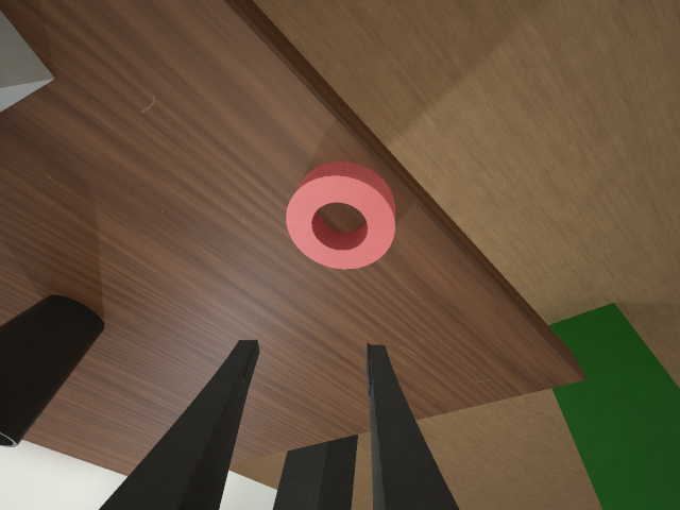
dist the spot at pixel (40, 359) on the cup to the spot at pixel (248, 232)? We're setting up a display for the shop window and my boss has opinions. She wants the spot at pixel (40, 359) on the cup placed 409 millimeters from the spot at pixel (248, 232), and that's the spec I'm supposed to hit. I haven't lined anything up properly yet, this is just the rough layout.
Just about 223 millimeters.
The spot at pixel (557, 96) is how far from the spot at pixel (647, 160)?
Roughly 386 millimeters.
